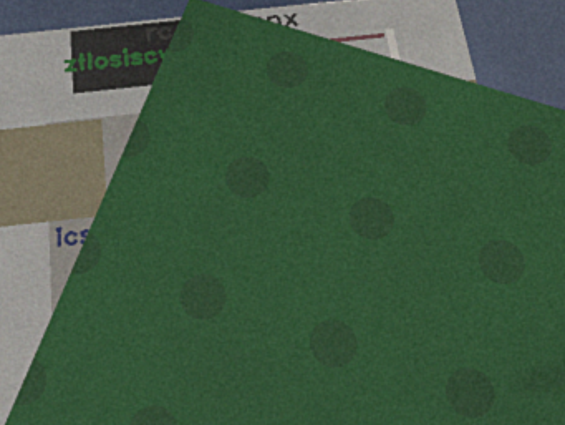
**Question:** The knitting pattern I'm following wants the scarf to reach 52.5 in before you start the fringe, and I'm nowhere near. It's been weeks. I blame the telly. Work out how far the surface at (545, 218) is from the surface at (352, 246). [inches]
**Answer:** around 2.6 in

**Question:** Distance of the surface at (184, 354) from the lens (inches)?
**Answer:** around 10.4 in

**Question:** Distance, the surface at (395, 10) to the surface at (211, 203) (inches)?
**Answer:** around 4.1 in

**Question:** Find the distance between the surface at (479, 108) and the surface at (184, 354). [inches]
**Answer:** around 5.3 in

